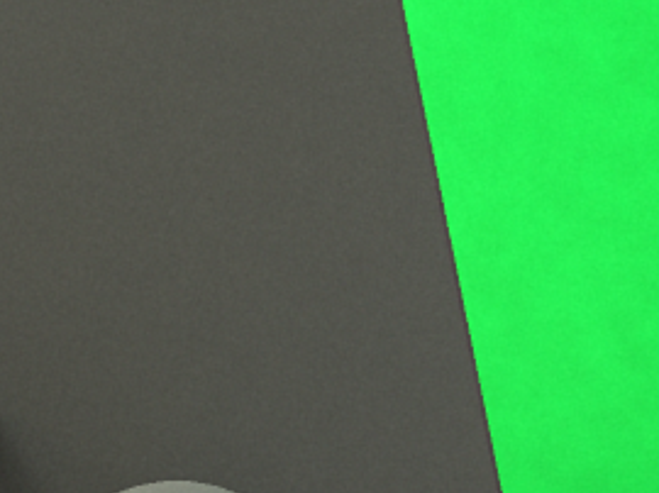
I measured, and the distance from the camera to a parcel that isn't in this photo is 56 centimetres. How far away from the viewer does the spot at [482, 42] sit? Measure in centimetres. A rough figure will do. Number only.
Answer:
138
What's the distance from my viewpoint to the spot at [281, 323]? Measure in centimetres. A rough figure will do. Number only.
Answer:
27
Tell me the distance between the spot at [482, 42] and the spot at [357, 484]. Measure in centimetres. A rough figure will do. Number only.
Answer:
120
